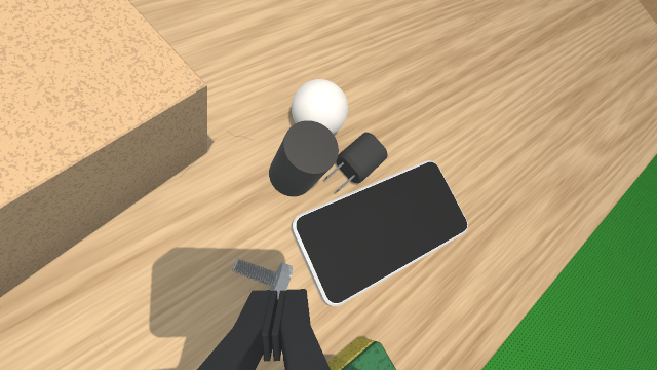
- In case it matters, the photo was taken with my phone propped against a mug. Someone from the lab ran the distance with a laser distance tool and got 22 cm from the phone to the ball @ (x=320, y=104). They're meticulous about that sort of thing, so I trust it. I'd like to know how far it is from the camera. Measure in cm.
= 22
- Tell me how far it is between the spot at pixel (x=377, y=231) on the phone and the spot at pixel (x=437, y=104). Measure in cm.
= 14.1
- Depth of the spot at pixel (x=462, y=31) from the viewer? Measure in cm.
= 34.7
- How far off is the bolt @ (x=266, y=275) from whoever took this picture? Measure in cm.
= 20
